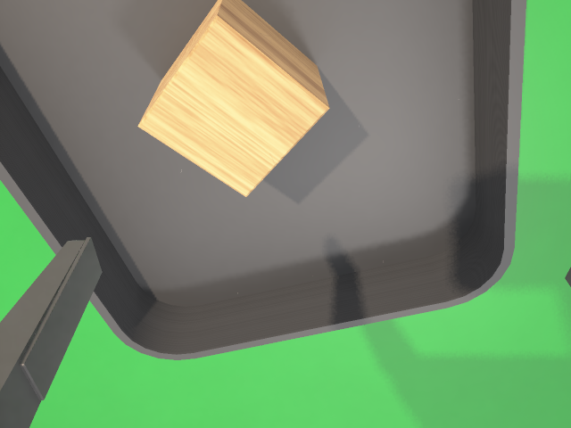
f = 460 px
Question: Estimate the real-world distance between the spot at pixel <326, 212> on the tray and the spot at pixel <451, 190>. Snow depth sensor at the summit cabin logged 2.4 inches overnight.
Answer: 2.4 inches

